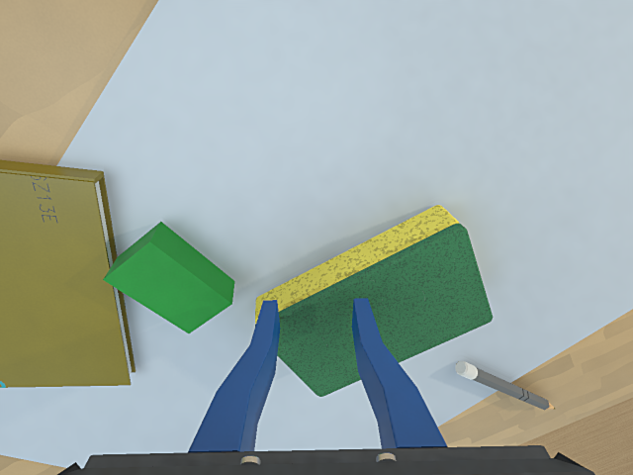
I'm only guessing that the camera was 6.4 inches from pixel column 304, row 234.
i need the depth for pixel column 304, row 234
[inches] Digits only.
6.3
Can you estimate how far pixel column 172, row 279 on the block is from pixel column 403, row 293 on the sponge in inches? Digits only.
4.2
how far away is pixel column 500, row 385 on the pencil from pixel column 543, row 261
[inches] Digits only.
4.4
